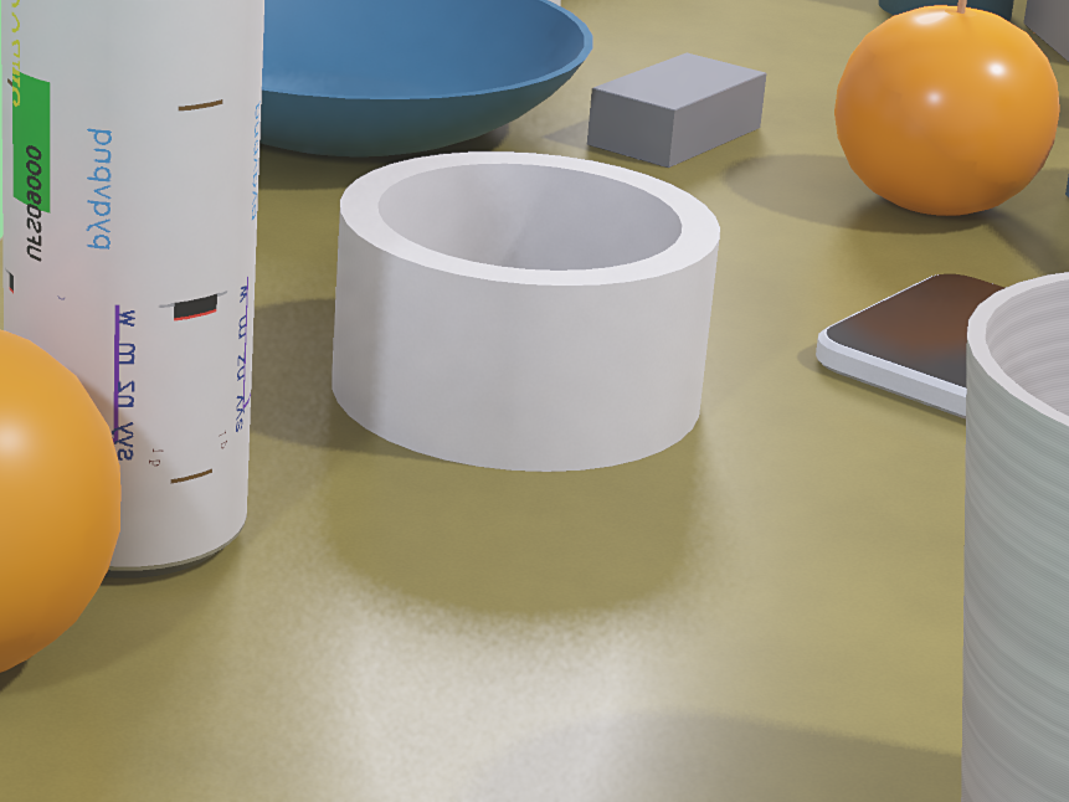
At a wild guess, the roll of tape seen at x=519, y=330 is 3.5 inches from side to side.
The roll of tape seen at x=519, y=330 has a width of 3.6 inches.
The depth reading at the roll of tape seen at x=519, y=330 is 22.4 inches.
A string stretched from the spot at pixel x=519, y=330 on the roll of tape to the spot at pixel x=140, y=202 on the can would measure 4.6 inches.
